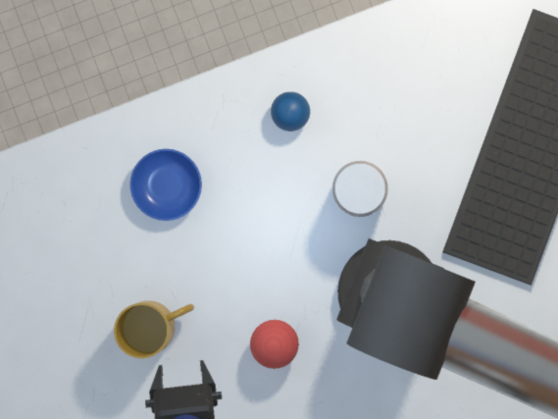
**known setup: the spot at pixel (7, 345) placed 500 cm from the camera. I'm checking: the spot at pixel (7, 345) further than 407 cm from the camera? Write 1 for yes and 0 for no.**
1

